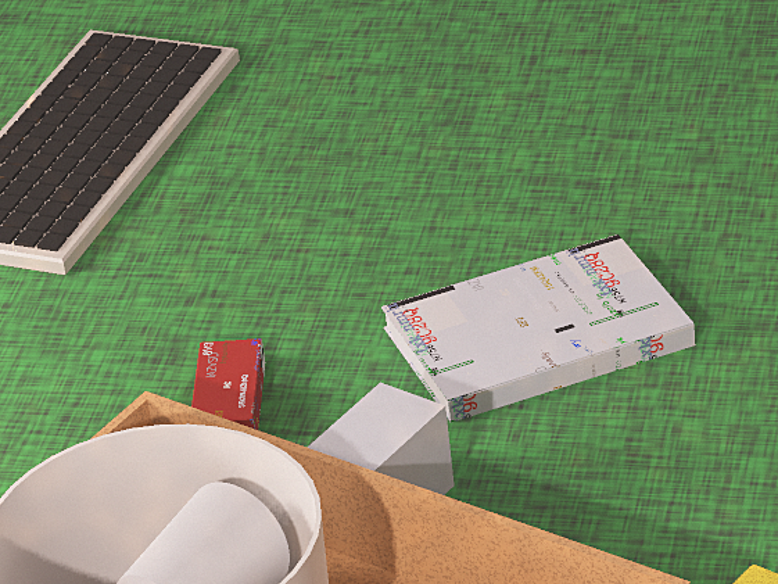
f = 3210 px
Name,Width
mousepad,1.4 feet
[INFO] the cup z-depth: 6.2 feet.
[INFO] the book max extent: 0.6 feet.
